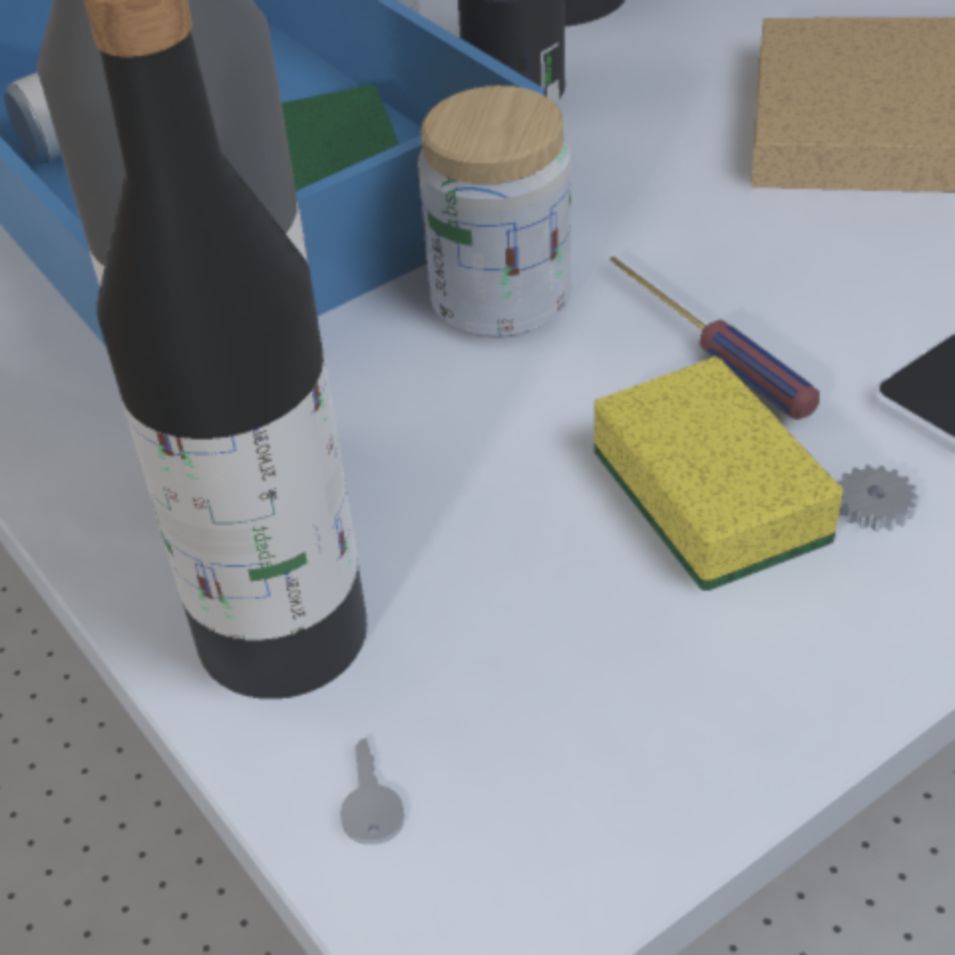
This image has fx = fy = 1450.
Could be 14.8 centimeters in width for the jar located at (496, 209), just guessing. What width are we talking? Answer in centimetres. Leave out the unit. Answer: 7.2
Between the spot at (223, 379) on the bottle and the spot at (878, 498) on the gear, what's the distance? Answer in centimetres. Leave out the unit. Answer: 31.6
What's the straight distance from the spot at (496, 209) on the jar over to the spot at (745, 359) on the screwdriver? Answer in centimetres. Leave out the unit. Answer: 13.9
